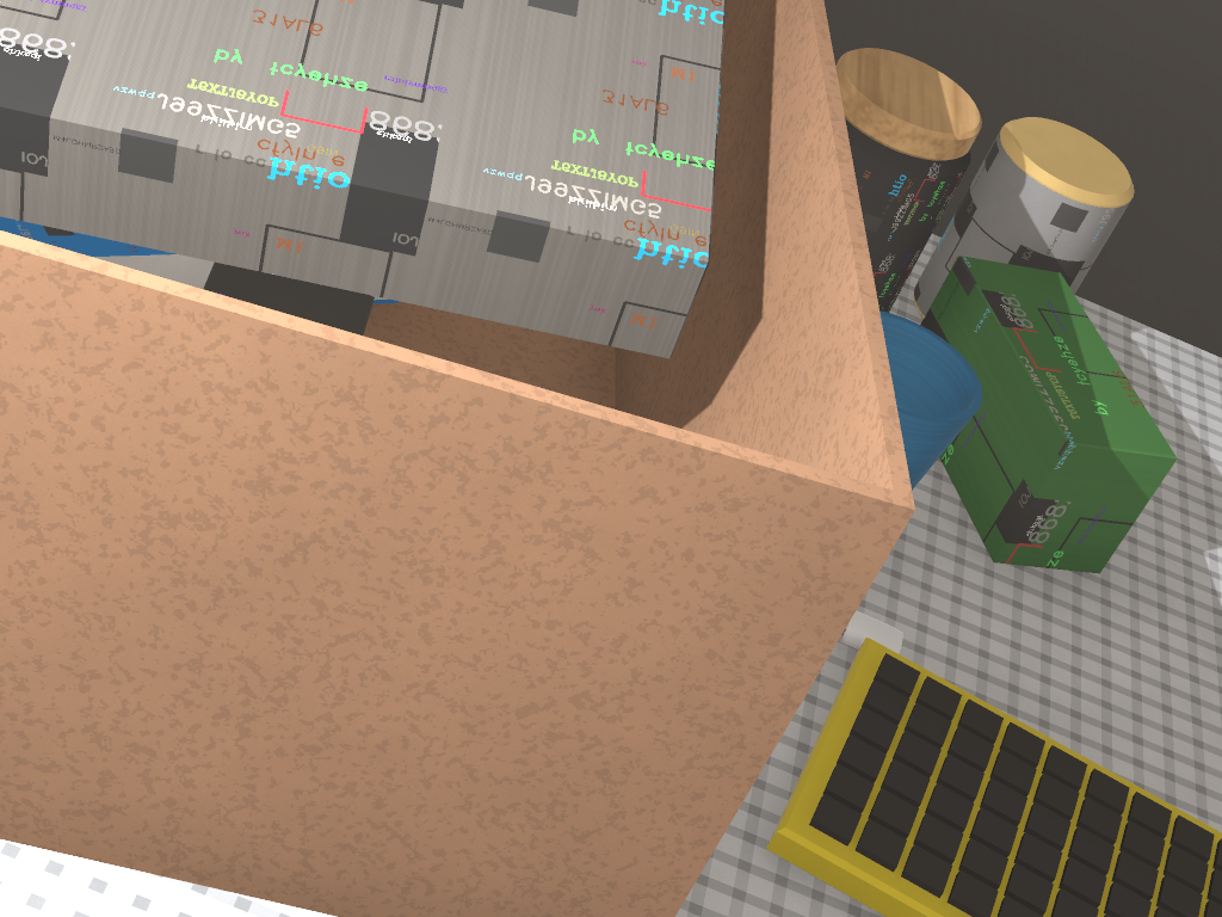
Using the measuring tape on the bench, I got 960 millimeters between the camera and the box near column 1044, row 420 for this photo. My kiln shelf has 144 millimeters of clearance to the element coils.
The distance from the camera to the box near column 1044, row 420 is 960 millimeters.
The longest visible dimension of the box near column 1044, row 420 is 154 millimeters.
